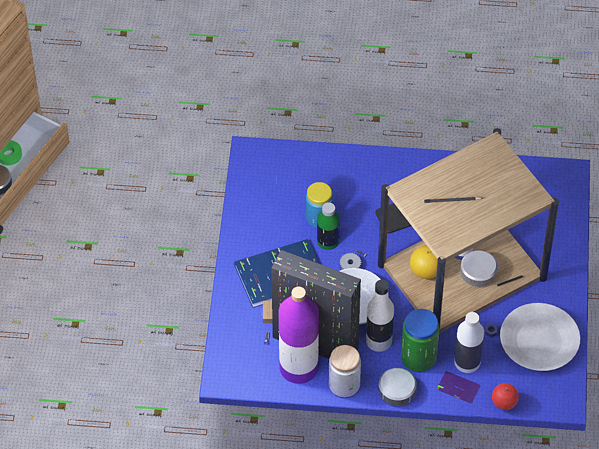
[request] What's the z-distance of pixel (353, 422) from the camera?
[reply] Close to 19 feet.
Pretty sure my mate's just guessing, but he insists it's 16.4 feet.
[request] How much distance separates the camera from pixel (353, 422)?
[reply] Looks like 19 feet.
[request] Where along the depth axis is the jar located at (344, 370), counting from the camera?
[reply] Maybe 16.5 feet.
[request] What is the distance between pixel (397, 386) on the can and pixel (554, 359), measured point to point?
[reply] My estimate is 1.2 feet.
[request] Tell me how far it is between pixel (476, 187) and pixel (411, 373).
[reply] My estimate is 1.5 feet.
